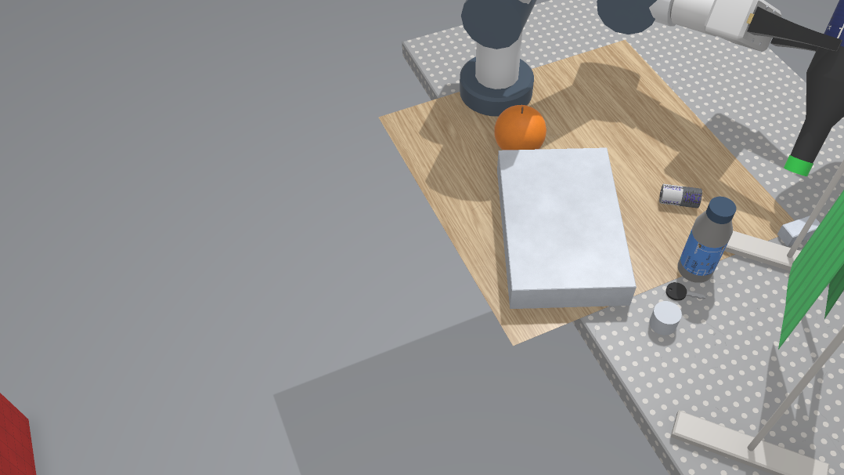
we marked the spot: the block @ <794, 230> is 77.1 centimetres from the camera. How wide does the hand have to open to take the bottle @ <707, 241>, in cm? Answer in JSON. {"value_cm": 3.4}
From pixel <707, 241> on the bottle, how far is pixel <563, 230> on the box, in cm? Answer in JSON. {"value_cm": 13.6}
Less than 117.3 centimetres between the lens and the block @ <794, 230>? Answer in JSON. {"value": true}
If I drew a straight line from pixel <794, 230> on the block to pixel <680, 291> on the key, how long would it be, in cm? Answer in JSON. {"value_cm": 14}
